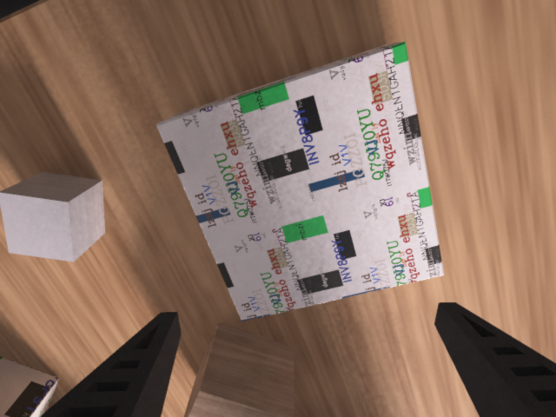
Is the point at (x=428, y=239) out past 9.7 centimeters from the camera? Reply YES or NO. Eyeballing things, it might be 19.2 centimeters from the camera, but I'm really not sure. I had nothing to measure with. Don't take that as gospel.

YES

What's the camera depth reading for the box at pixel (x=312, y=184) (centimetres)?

14.5 centimeters

